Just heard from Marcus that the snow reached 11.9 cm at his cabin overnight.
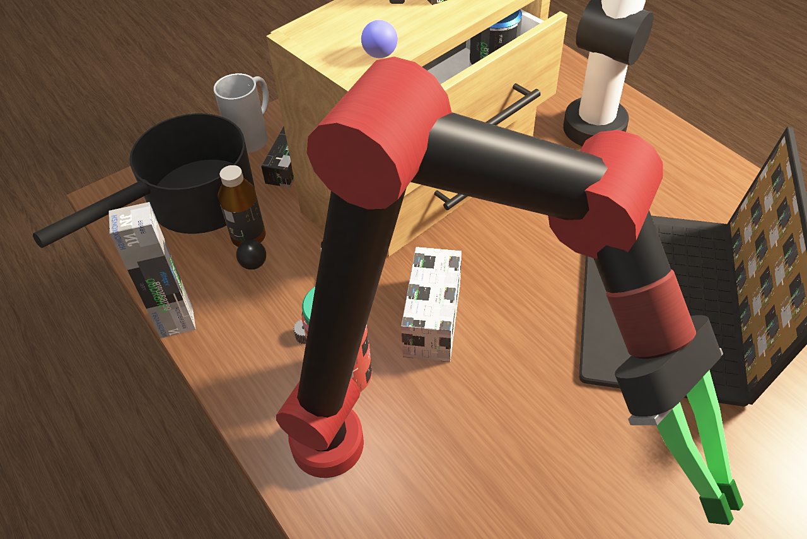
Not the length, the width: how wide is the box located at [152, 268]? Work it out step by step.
Depth ≈ 92.7 cm
Edge pixels: (132, 278), (173, 261)
Span in the image = √((173 − 132)² + (278 − 261)²) = 44 px
Focal length ≈ 760 px
Actual span = depth × span in the image / focal length = 92.7 × 44 / 760 = 5.4 cm
